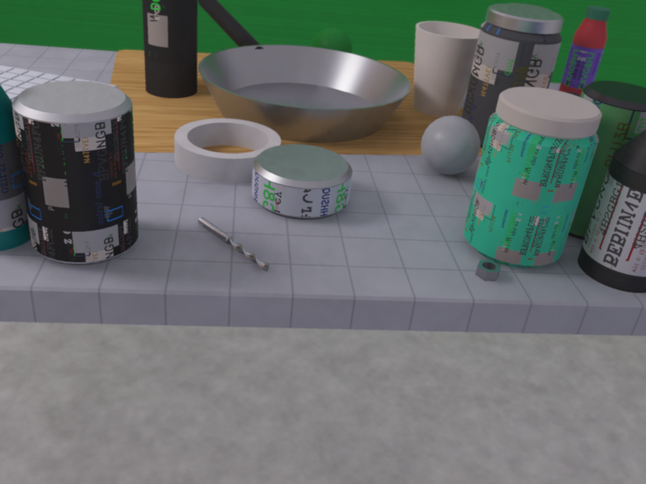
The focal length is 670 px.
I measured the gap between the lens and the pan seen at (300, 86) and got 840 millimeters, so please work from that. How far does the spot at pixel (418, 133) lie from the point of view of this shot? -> 750 millimeters
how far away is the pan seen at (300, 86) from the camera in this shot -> 840 millimeters
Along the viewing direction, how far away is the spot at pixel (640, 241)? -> 481 millimeters
